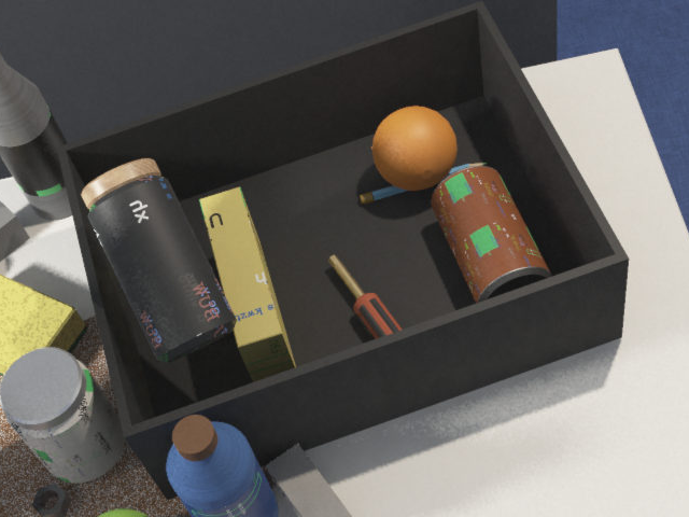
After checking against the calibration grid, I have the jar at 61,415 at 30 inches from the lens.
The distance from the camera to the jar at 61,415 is 30 inches.
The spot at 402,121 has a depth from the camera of 34.7 inches.
